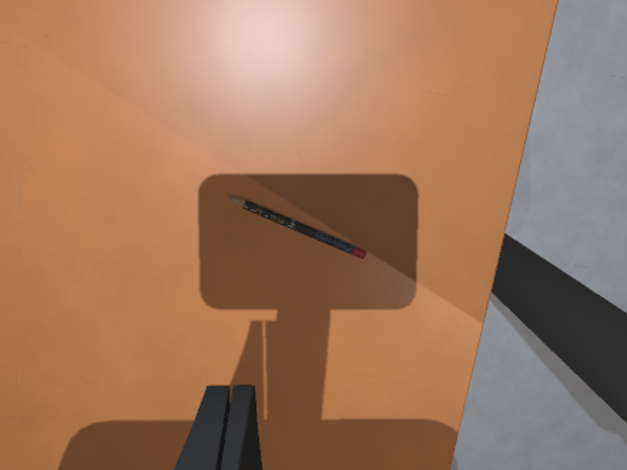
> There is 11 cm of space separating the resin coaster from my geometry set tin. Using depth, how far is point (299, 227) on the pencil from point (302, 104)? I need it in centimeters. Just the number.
9
